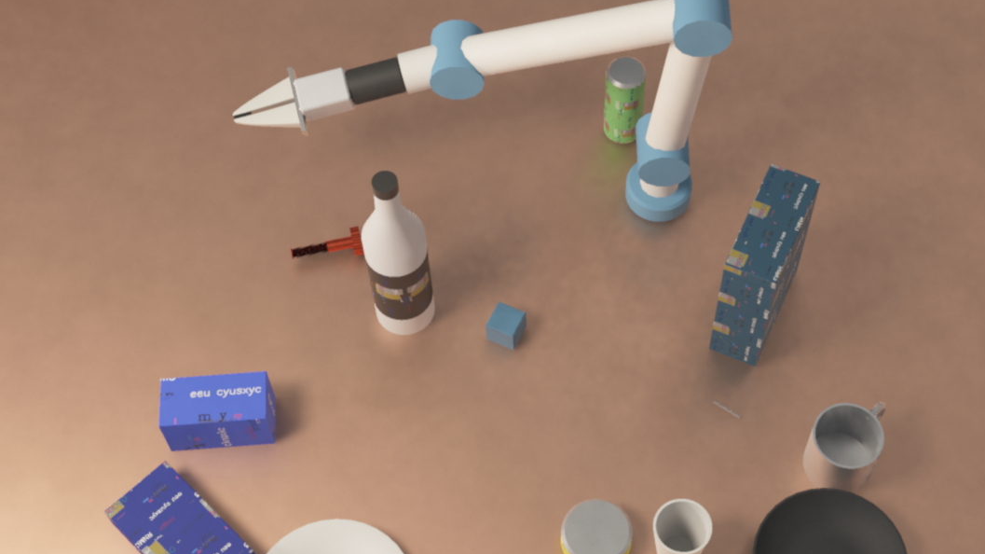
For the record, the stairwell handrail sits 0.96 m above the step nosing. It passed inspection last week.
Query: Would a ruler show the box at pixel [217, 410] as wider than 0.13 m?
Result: nope
